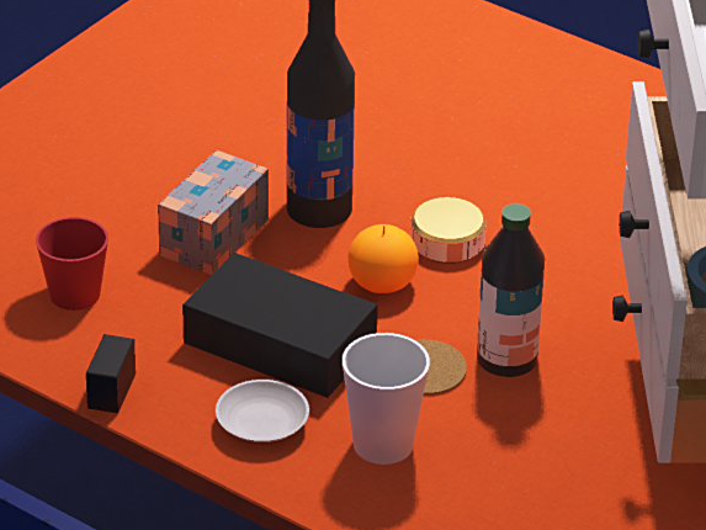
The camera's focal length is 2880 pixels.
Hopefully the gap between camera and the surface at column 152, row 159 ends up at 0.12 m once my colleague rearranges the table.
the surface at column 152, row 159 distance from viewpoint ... 3.39 m.
